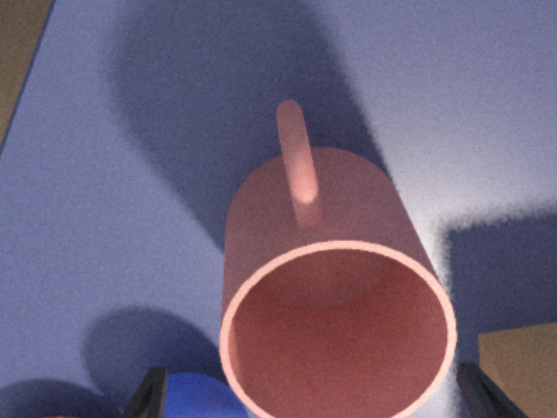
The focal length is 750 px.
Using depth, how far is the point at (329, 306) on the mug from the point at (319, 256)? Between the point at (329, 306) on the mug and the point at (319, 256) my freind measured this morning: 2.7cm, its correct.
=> 2.7cm.
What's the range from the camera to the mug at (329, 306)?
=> Roughly 35.4cm.
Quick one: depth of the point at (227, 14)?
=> Roughly 30.2cm.
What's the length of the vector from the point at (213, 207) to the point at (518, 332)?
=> Roughly 16cm.
